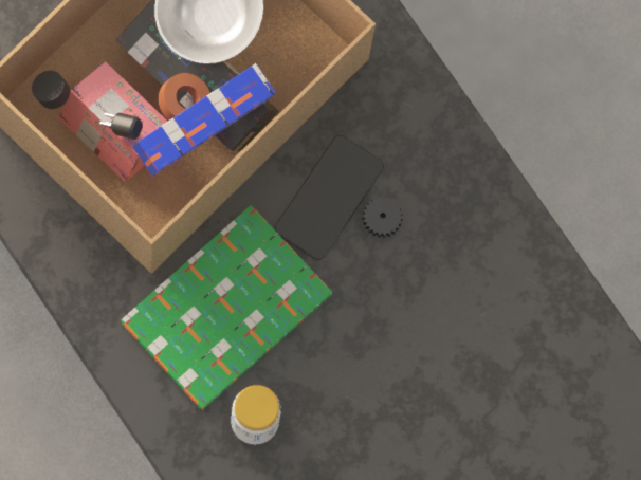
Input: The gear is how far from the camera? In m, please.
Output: 5.2 metres
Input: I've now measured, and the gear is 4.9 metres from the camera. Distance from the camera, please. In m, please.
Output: 4.9 metres
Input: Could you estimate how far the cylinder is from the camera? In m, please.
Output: 4.8 metres
